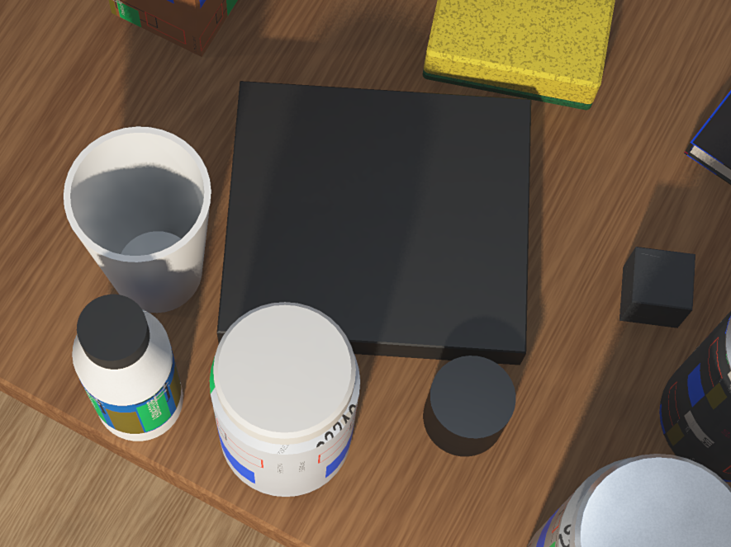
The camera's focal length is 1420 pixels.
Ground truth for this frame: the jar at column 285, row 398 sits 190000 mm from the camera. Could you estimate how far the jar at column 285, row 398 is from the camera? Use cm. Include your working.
190000 mm can't be right, so I'll go by the picture.
Actual span: about 6.3 cm
Opposite edges: (211, 399), (358, 399)
Span in pixels = 358 - 211 = 147 px
Distance = focal length * actual span / span in pixels = 1420 * 6.3 / 147 = 60.9 cm
